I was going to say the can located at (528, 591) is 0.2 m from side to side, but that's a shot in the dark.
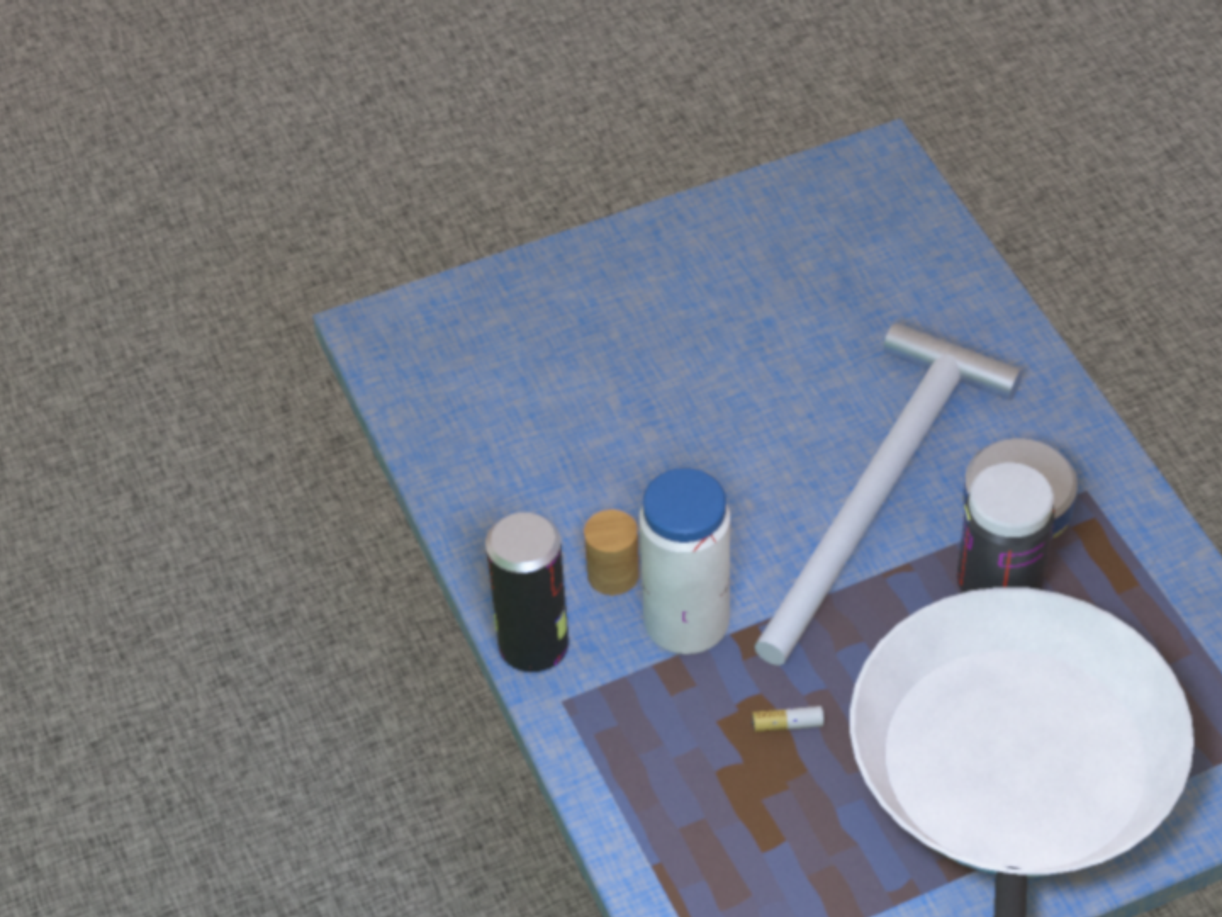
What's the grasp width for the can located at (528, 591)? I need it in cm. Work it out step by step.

Depth ~ 183.1 cm
Opposite edges: (493, 595), (564, 589)
Size in pixels = sqrt((564 - 493)**2 + (595 - 589)**2) = 71 px
Focal length ~ 2580 px
True size = depth * size in pixels / focal length = 183.1 * 71 / 2580 = 5.0 cm
